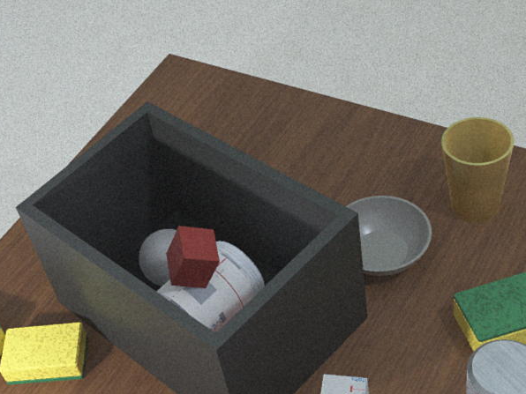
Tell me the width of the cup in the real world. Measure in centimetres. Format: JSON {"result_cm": 6.7}
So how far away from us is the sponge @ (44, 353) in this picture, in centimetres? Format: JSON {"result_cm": 109}
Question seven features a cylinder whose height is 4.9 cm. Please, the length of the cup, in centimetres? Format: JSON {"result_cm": 11.8}
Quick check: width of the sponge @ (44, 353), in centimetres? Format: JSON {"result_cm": 6.4}
